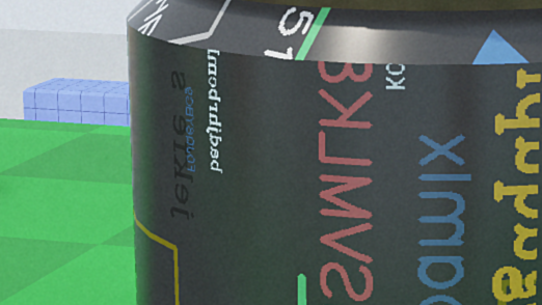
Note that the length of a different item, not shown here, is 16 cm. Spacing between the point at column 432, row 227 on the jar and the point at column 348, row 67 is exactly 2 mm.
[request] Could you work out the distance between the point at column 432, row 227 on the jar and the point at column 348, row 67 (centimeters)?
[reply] Roughly 2 cm. The 2 mm figure must have the wrong number or unit.
